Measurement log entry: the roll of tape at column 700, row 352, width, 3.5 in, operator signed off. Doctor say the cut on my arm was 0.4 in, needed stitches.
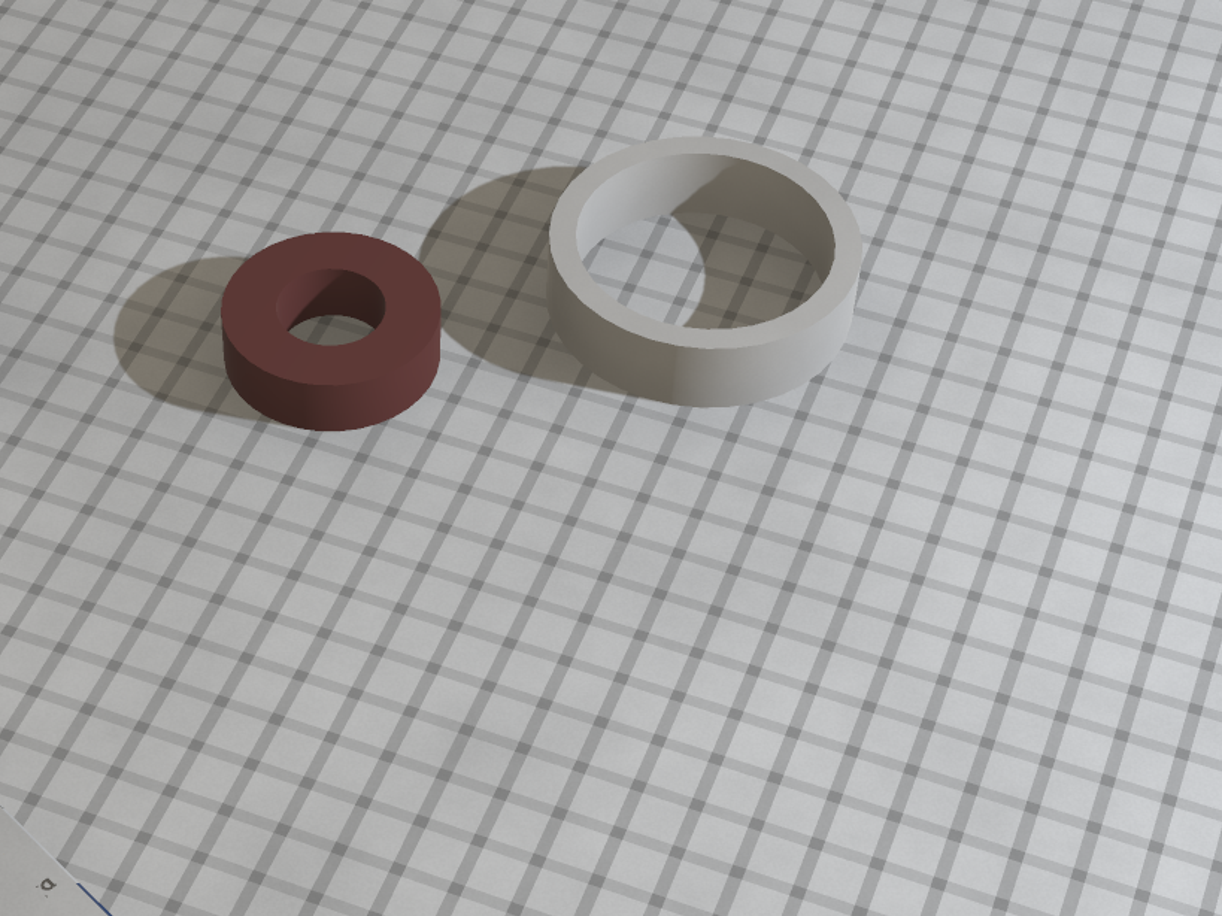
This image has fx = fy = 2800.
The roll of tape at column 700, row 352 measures 3.5 in across.
